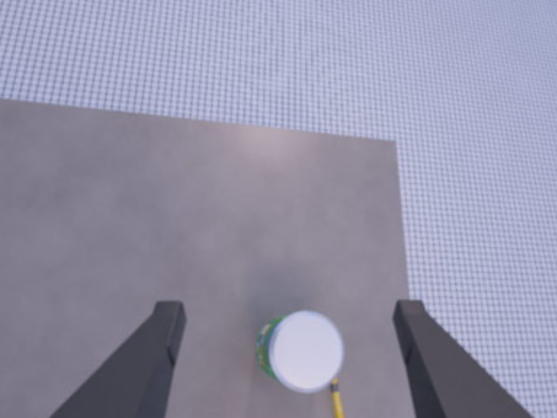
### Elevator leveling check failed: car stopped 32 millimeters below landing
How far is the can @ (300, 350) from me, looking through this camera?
approximately 367 millimeters

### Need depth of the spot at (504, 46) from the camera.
approximately 1651 millimeters

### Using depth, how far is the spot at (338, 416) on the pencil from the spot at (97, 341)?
approximately 287 millimeters

